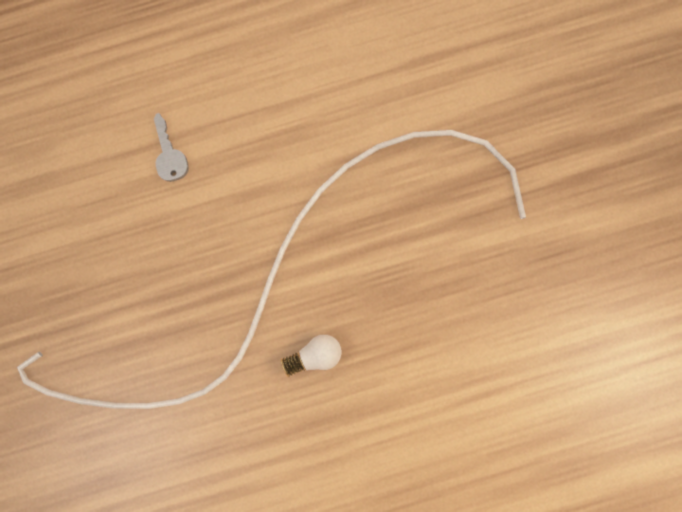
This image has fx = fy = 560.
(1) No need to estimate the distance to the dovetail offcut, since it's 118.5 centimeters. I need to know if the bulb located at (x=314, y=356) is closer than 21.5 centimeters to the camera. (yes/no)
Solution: no
